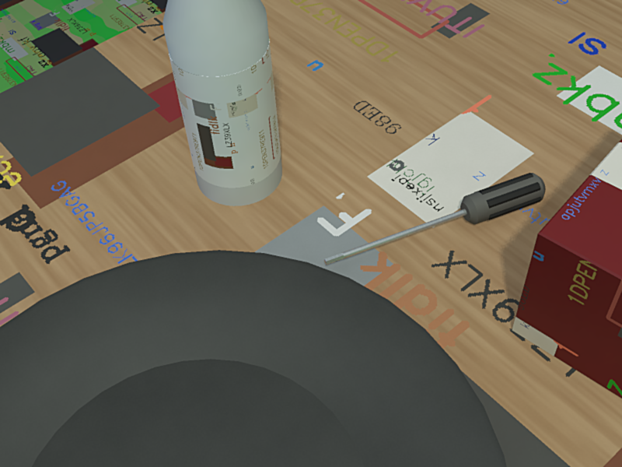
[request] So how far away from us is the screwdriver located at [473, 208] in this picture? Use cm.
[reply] Approx. 42.6 cm.
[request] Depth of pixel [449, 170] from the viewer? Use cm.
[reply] Approx. 46.5 cm.
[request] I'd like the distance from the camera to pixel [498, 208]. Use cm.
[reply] Approx. 42.9 cm.
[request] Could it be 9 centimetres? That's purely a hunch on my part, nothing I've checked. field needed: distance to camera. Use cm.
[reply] Approx. 42.9 cm.
